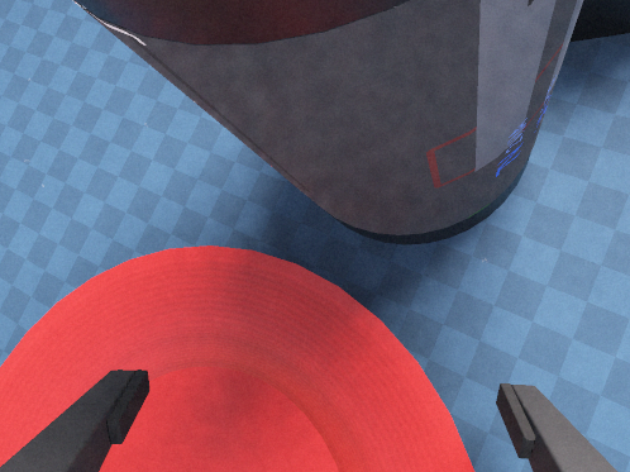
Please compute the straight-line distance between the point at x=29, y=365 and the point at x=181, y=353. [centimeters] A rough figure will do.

Roughly 5cm in a straight line.

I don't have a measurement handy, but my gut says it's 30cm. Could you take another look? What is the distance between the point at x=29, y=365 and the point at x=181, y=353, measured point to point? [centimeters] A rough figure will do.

approx 5cm

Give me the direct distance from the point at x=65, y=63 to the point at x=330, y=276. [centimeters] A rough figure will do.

Around 14cm.

